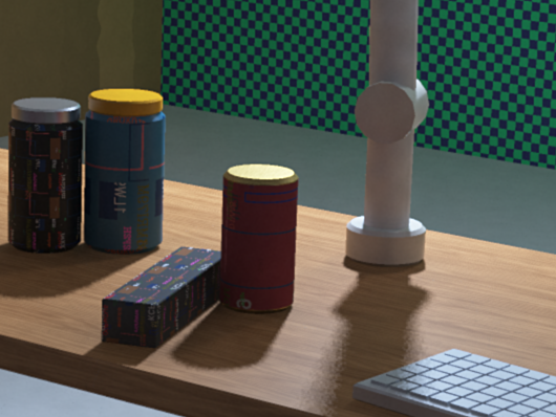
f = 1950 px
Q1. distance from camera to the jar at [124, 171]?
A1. Around 1.86 m.

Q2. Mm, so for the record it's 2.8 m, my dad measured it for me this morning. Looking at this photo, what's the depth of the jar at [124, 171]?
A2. 2.8 m.

